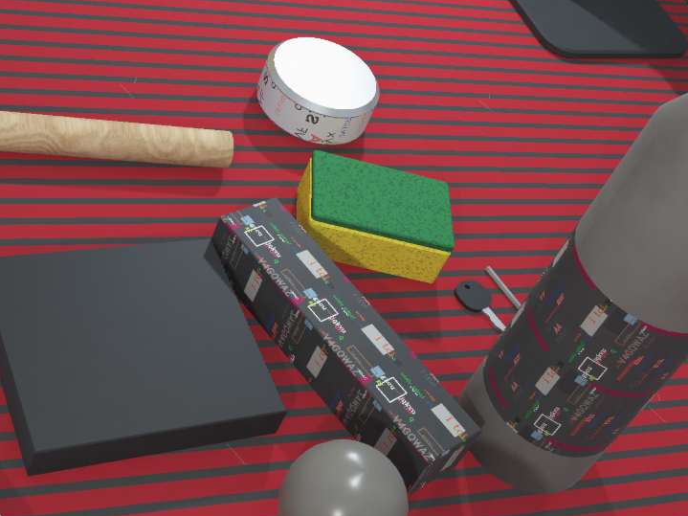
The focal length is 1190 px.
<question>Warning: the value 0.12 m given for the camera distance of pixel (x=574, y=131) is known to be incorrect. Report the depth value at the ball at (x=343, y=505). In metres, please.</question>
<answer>0.578 m</answer>
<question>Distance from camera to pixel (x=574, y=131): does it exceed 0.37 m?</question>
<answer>yes</answer>
